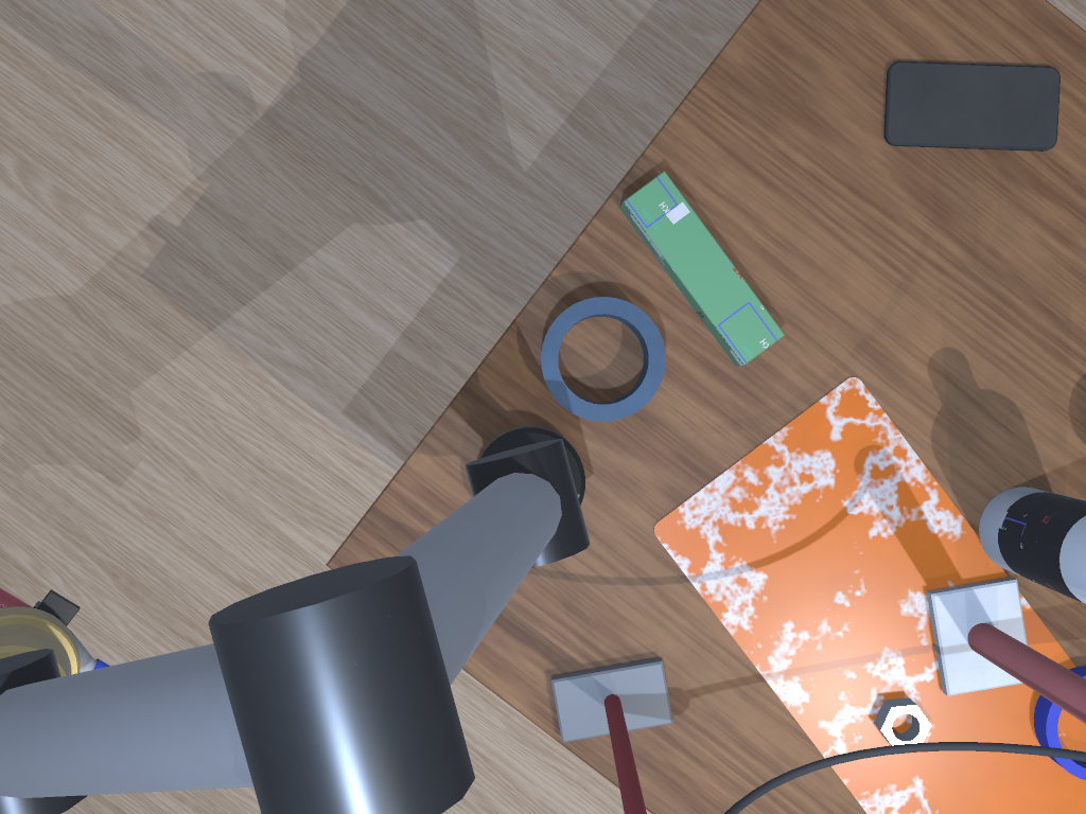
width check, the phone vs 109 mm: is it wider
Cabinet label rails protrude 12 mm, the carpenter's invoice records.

no

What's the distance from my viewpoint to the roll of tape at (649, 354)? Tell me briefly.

The distance between the lens and the roll of tape at (649, 354) is 911 mm.

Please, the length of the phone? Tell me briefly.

The true length of the phone, not its pixel size, is 150 mm.

